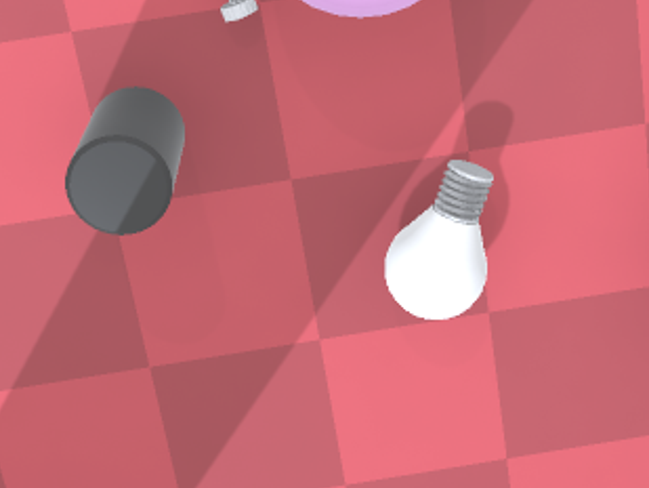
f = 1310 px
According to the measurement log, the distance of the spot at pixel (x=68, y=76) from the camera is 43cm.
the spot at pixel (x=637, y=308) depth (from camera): 46.8cm
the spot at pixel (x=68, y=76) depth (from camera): 43cm
